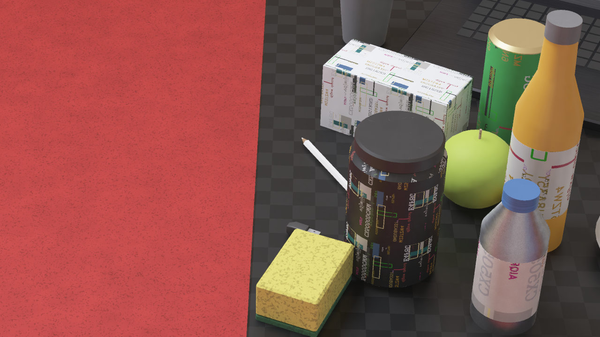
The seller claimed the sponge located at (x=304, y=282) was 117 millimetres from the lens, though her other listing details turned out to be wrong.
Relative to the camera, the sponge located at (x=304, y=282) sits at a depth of 1172 millimetres.
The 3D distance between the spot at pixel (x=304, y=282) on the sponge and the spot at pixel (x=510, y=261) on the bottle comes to 173 millimetres.
